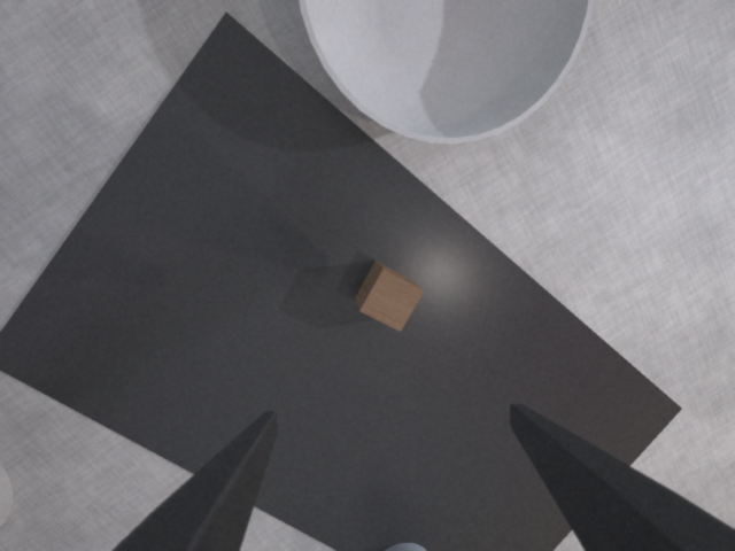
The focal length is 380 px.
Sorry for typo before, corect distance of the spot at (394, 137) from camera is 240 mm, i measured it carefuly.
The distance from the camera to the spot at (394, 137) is 240 mm.
